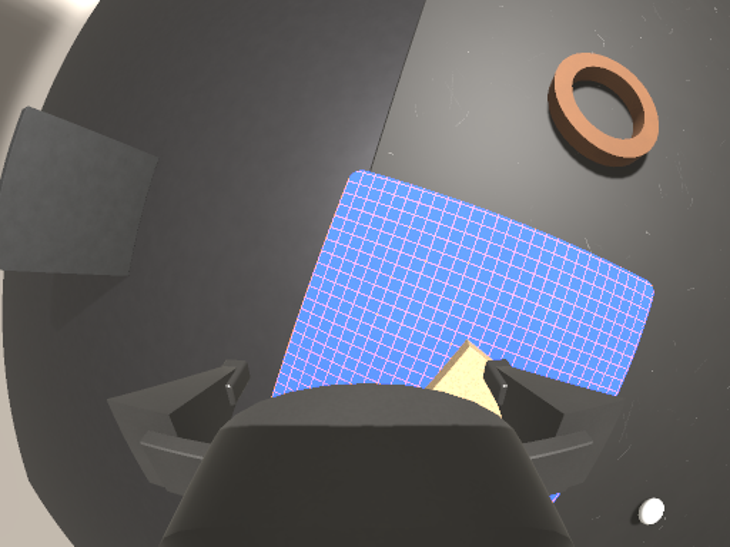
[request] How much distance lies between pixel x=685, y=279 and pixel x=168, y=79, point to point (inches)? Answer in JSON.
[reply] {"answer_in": 76.9}
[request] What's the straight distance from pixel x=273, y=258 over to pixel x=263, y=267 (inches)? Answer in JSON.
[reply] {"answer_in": 1.8}
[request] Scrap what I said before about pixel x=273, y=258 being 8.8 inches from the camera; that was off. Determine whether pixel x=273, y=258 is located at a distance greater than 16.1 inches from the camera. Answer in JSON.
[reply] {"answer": true}
